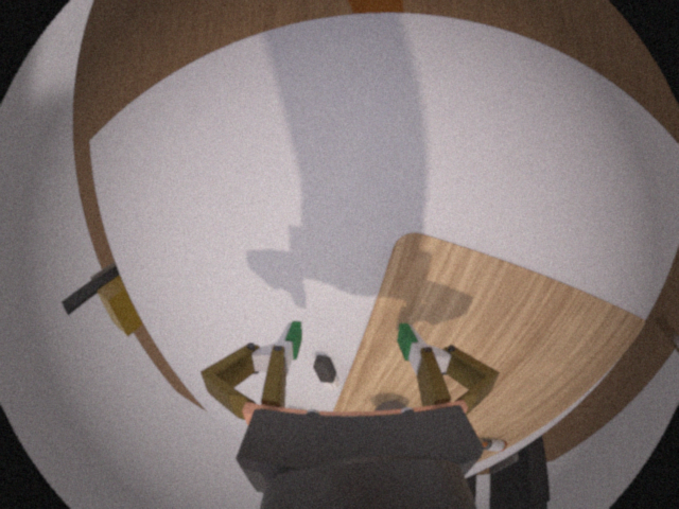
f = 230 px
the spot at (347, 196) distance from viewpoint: 0.125 m.
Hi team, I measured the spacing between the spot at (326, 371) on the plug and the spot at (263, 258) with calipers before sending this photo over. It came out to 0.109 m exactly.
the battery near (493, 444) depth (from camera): 0.195 m.
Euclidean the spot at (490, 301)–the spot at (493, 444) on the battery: 0.28 m.
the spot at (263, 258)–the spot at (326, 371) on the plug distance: 0.109 m.
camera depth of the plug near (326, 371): 0.18 m.
